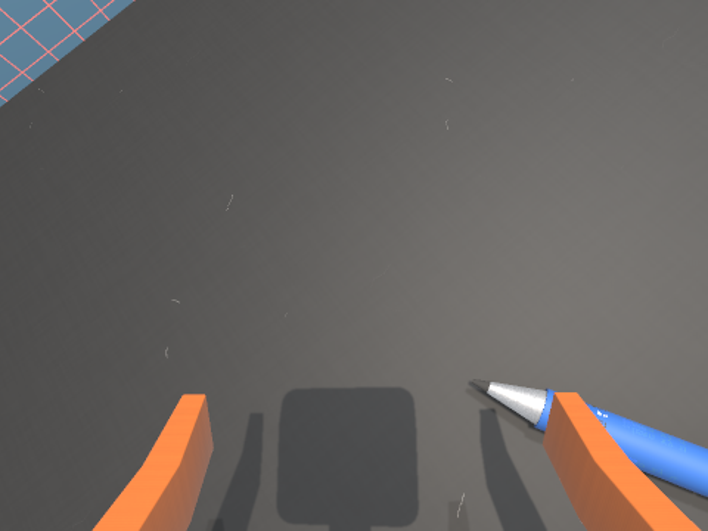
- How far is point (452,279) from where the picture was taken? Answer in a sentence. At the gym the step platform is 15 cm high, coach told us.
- Point (452,279) sits 23.3 cm from the camera.
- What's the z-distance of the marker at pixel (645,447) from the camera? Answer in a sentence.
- The marker at pixel (645,447) has a depth from the camera of 18.4 cm.
